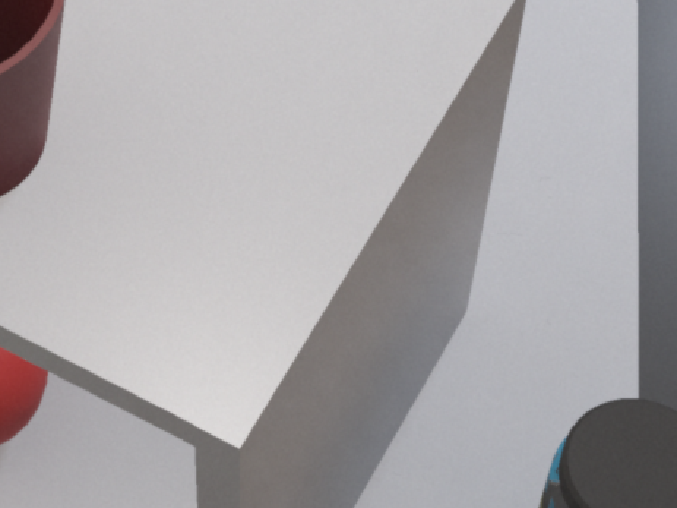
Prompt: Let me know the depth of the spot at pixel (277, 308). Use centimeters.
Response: 72.4

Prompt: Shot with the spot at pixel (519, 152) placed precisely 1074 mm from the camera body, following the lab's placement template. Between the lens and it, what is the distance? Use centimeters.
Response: 107.4

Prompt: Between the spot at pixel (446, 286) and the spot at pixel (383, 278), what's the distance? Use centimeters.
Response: 14.5

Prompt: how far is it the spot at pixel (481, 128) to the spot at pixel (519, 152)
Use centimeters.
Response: 22.8

